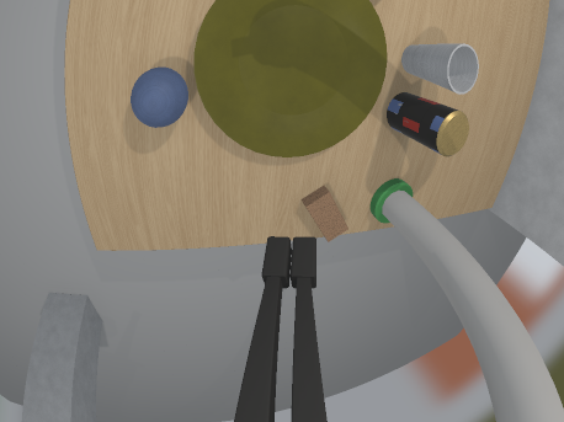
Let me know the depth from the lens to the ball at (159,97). The range from the camera to the ball at (159,97) is 8.9 inches.
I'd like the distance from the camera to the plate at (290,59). In camera coordinates, the plate at (290,59) has a depth of 11.5 inches.
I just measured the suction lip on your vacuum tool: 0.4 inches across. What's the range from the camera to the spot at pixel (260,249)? The depth of the spot at pixel (260,249) is 55.1 inches.
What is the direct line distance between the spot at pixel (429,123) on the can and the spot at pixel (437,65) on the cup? The Euclidean distance from the spot at pixel (429,123) on the can to the spot at pixel (437,65) on the cup measures 3.1 inches.
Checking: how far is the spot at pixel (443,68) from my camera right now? In camera coordinates, the spot at pixel (443,68) has a depth of 9.7 inches.
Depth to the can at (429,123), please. Along the camera's viewing axis, the can at (429,123) is 11.3 inches out.
